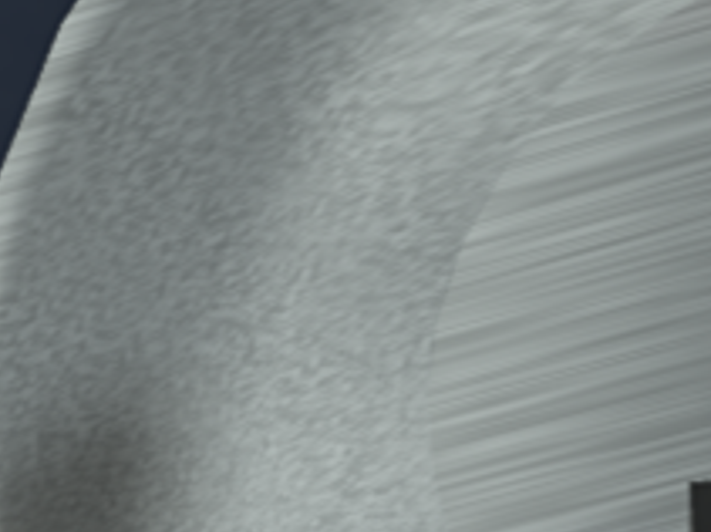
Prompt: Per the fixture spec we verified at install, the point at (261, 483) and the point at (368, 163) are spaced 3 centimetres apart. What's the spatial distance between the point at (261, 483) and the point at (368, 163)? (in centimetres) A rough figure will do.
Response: 3 centimetres.

